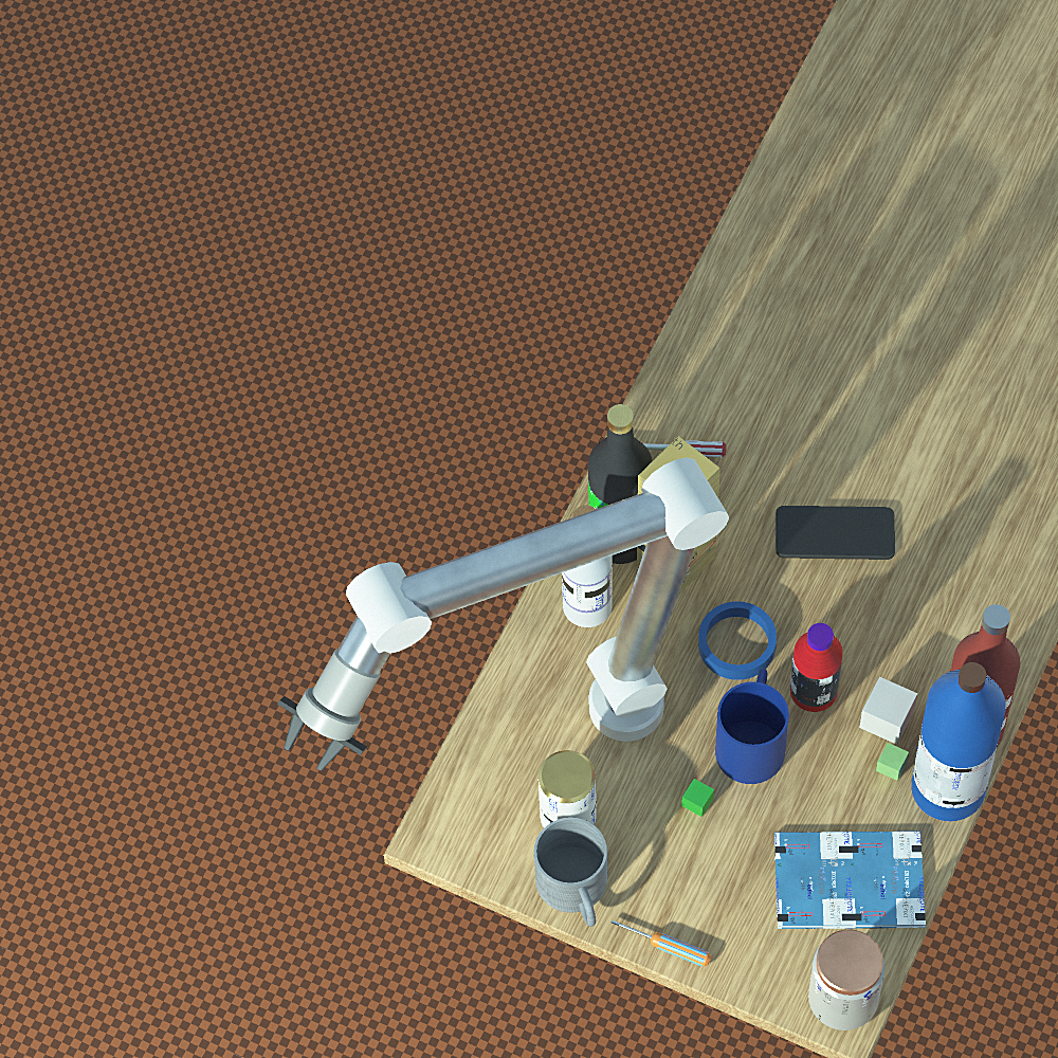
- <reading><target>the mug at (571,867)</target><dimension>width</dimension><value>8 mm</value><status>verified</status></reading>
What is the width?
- It looks closer to 8 cm, so I'd double-check that 8 mm.
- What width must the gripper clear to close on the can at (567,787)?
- 6 cm
